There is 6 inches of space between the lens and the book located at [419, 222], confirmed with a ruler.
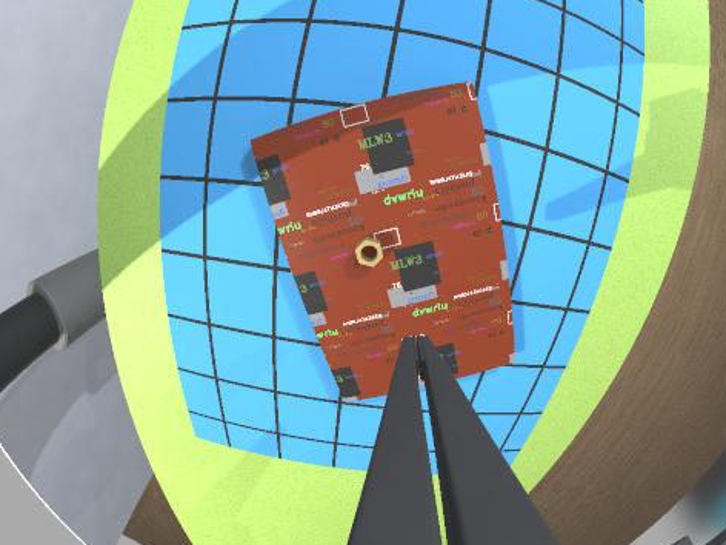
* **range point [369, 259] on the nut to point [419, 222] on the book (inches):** 1
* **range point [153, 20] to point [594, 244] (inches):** 12
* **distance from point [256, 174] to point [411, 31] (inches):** 4
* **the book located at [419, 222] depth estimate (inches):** 6
